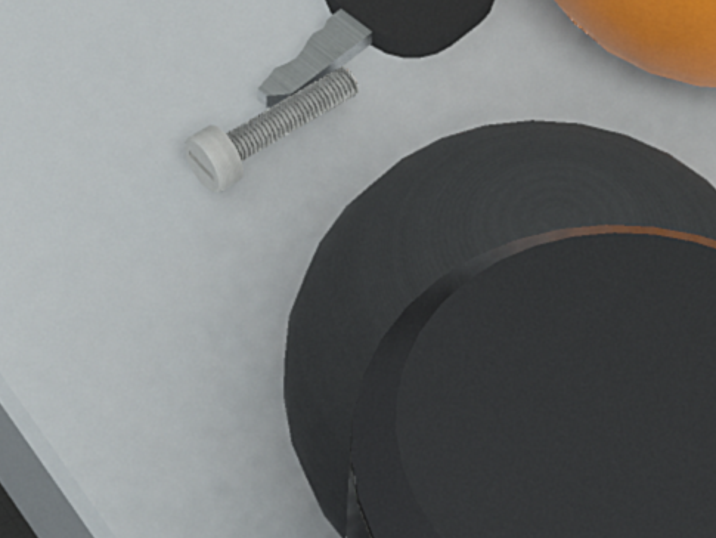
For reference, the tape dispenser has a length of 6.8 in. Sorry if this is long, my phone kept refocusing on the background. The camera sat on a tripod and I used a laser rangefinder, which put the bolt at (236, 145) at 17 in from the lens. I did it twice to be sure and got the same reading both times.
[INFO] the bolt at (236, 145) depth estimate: 17 in
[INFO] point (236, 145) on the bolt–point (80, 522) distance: 2.2 in
